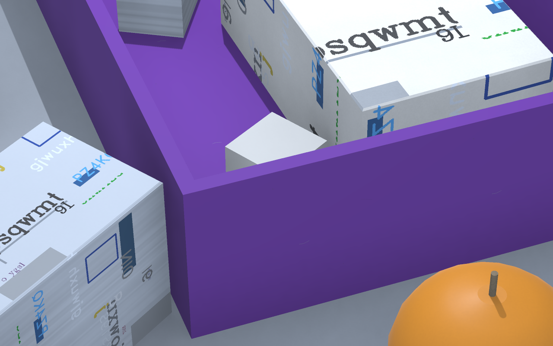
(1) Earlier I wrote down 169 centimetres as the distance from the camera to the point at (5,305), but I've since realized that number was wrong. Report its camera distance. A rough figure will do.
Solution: Maybe 56 centimetres.
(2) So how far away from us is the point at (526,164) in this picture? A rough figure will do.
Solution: 65 centimetres or so.
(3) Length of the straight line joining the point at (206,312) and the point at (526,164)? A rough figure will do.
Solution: About 14 centimetres, straight-line.
